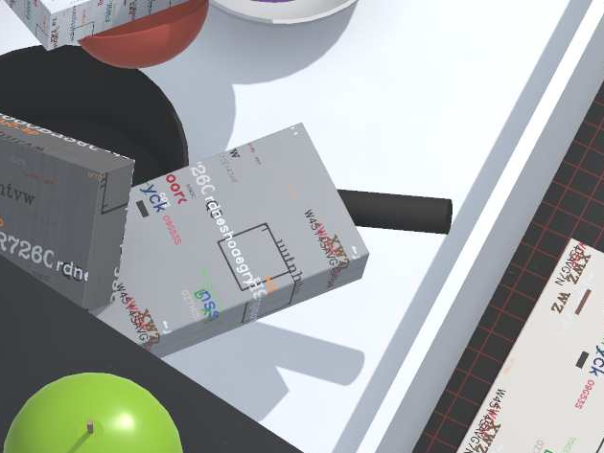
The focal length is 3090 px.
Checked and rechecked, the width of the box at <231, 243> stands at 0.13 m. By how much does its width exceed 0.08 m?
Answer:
That would be 0.05 m.
